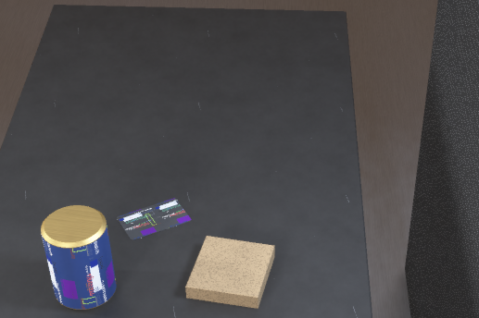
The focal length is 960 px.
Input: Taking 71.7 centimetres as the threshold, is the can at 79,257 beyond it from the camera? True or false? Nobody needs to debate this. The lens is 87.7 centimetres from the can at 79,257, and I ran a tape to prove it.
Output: true
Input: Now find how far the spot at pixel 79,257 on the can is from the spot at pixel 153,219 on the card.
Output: Straight line: 16 centimetres.
